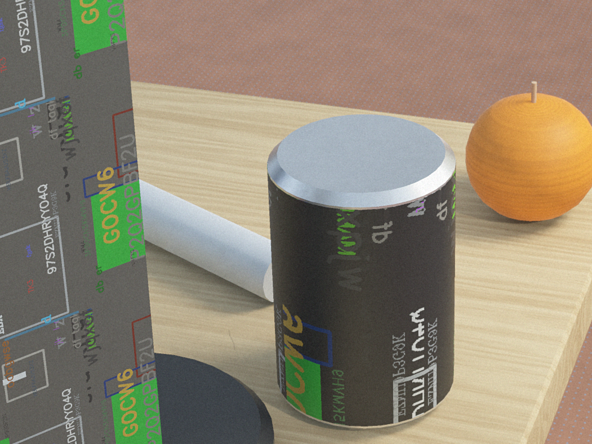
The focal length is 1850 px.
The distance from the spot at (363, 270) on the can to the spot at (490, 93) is 171 centimetres.
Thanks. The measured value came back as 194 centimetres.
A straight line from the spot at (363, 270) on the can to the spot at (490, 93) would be 194 centimetres long.
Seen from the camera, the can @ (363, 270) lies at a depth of 81 centimetres.
